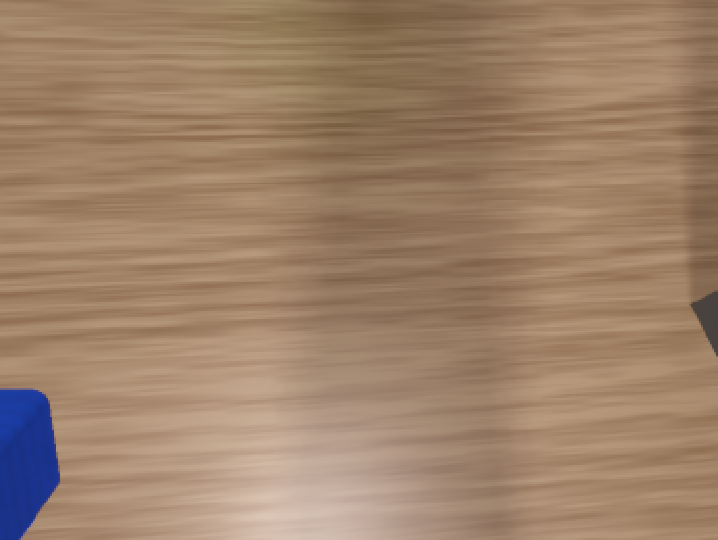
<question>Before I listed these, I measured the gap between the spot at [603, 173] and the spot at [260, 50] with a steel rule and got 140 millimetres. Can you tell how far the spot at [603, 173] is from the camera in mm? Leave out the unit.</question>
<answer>346</answer>
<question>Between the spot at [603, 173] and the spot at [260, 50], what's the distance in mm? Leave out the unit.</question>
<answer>140</answer>
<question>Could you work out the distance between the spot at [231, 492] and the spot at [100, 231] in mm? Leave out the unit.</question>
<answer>100</answer>
